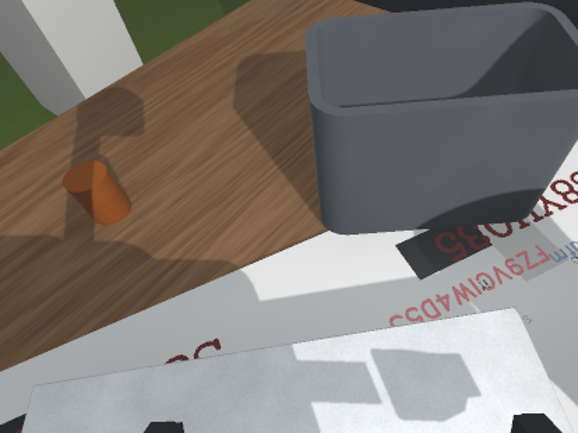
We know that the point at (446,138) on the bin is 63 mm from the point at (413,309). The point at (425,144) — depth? In camera coordinates, the point at (425,144) has a depth of 126 mm.
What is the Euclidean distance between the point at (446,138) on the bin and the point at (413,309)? Measured in 3D, the distance from the point at (446,138) on the bin to the point at (413,309) is 63 mm.
